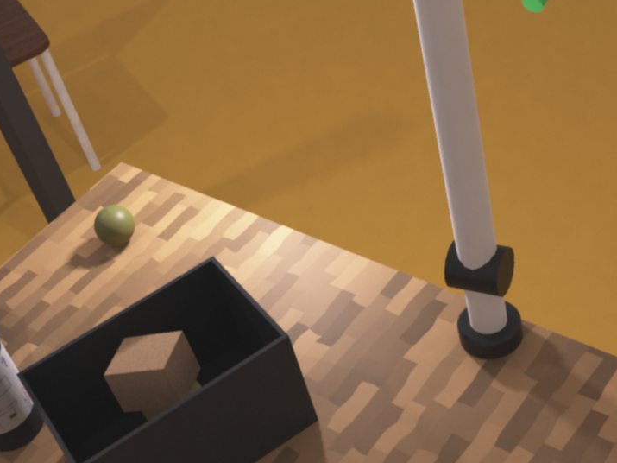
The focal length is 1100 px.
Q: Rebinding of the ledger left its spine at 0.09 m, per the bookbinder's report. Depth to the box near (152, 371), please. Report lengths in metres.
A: 1.37 m.
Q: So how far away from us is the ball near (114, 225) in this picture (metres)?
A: 1.78 m.
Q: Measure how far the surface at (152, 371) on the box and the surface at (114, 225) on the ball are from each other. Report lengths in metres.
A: 0.47 m.
